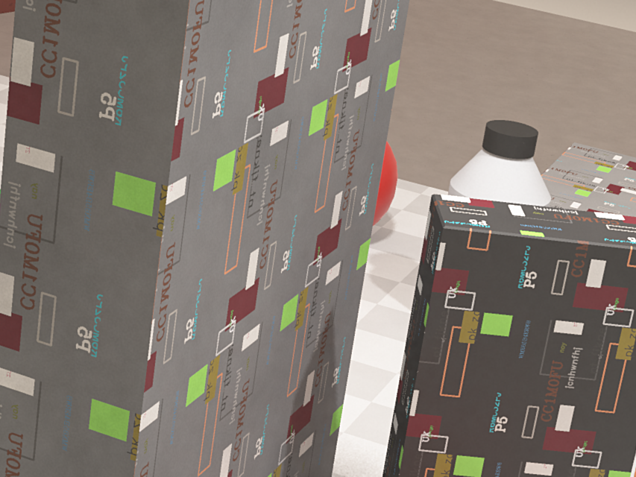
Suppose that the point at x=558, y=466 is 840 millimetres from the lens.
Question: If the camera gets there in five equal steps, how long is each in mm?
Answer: 168 millimetres

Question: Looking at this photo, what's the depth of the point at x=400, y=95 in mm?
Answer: 5196 millimetres

